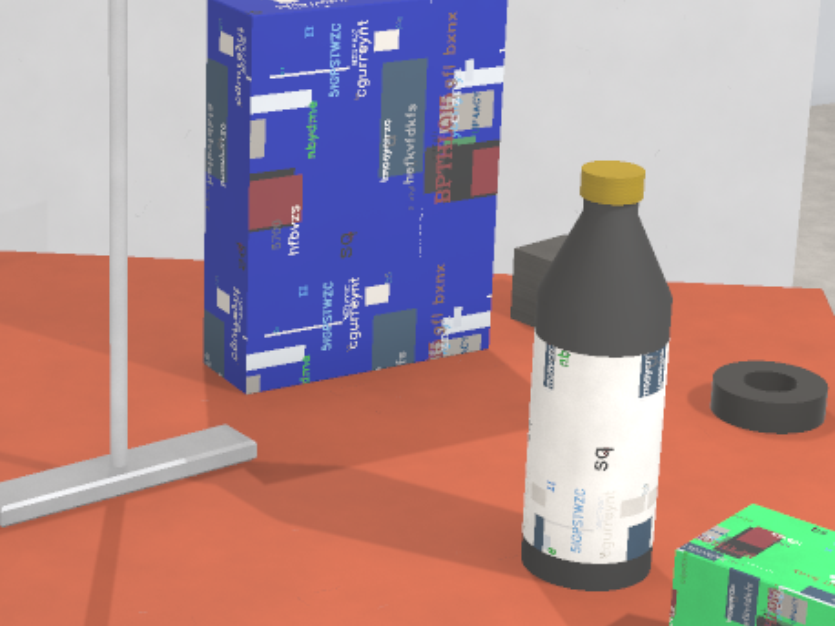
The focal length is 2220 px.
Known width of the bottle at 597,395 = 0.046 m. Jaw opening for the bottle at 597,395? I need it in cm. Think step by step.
Actual span ≈ 4.6 cm, as given
So the width is 4.6 cm.
